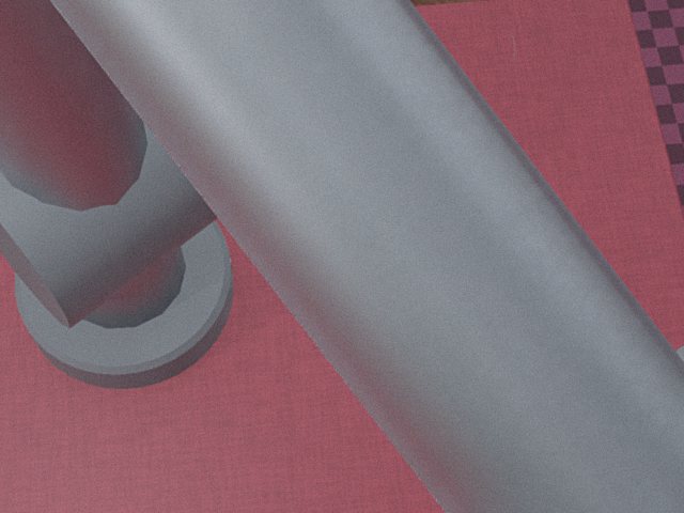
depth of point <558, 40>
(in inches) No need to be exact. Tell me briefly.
Around 37 inches.
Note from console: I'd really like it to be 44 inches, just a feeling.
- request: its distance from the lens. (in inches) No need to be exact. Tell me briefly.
About 37 inches from the camera.
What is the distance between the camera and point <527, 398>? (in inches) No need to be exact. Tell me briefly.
Close to 13 inches.
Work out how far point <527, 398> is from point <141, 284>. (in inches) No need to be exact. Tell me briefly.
I get 18 inches.
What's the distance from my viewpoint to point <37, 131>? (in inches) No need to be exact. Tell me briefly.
I'd say 24 inches.
